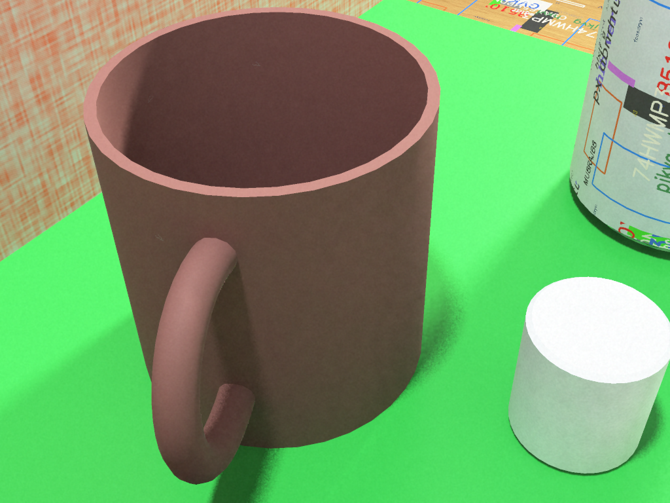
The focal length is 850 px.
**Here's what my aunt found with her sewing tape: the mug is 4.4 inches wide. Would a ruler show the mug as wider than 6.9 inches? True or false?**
False.

